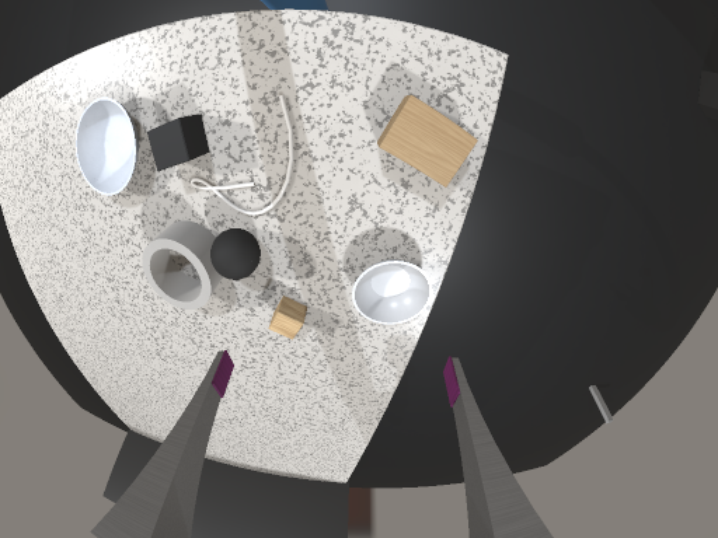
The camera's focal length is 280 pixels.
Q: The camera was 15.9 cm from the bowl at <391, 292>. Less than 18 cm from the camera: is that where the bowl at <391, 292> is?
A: yes
